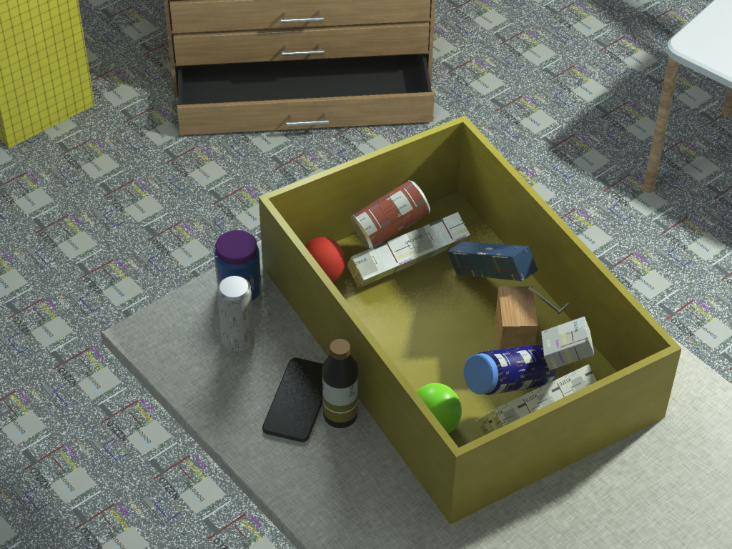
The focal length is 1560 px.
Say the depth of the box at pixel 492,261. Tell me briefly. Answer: 2.55 metres.
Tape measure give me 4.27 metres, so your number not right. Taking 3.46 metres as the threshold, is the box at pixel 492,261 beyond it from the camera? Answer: Yes.
